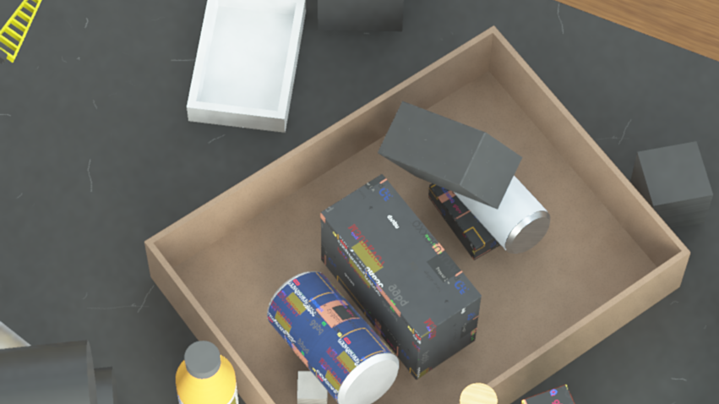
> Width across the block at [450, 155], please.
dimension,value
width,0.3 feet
0.3 feet
